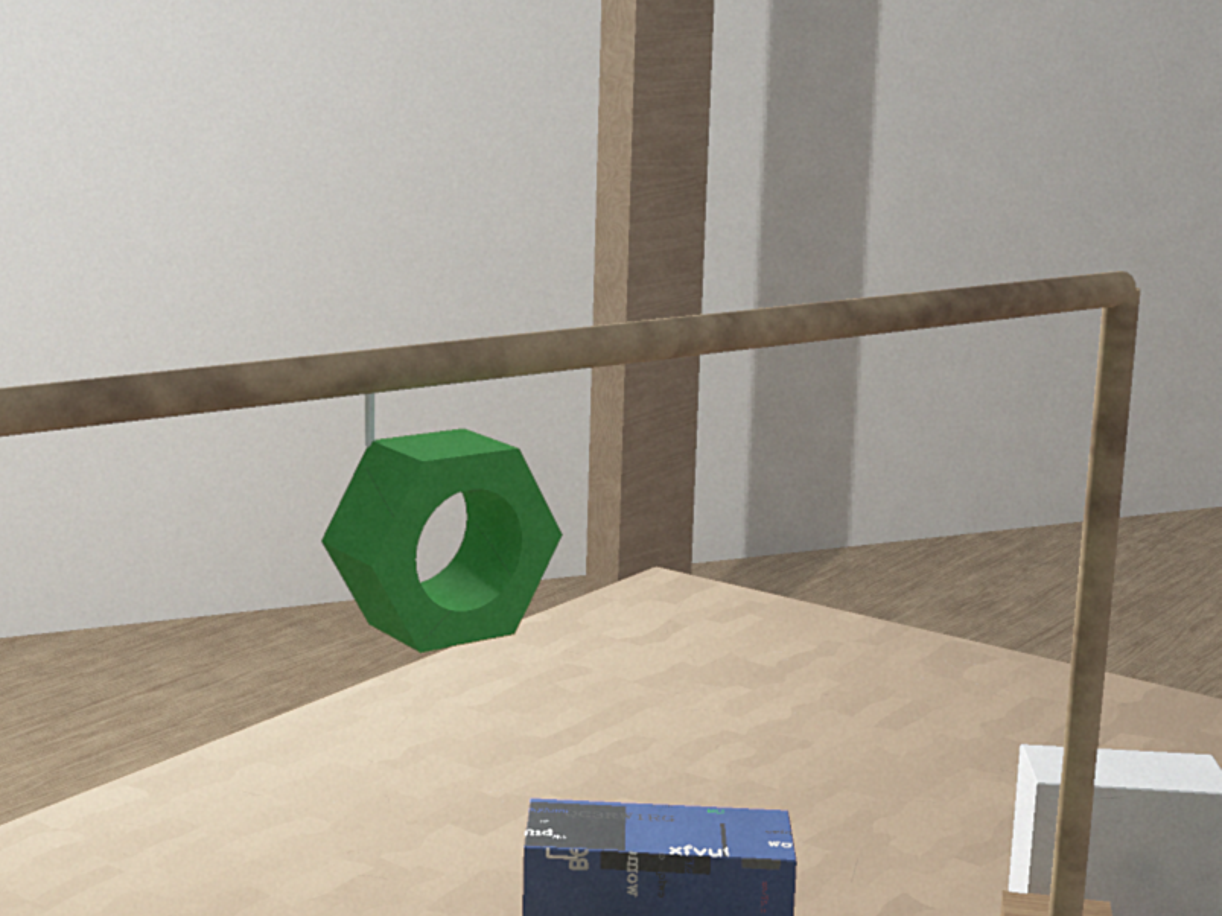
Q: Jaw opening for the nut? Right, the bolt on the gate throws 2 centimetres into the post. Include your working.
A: Distance ≈ 33.2 cm
Edges: (345, 490), (538, 583)
Apparent size = √((538 − 345)² + (583 − 490)²) = 214 px
Focal length ≈ 2010 px
Real size = distance × apparent size / focal length = 33.2 × 214 / 2010 = 3.5 cm
